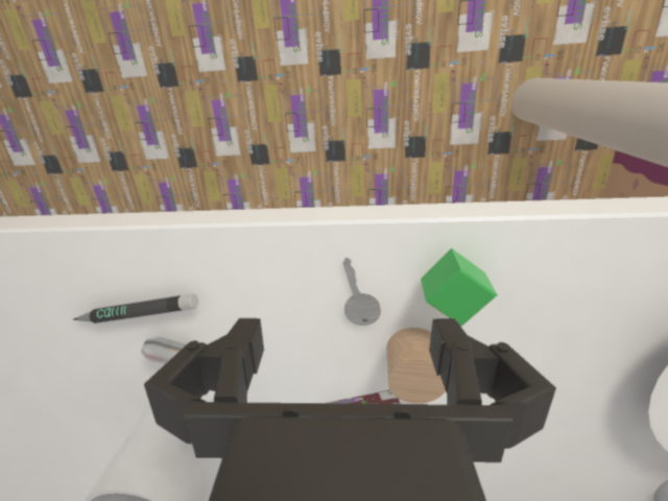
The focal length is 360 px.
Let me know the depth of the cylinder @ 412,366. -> approx. 23.1 centimetres
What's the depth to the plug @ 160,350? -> approx. 27 centimetres
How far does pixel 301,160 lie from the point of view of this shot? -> approx. 93.3 centimetres
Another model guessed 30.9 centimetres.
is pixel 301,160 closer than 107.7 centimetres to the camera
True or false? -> true
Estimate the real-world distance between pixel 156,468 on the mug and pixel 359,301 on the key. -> approx. 17.4 centimetres
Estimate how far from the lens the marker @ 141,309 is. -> approx. 26 centimetres
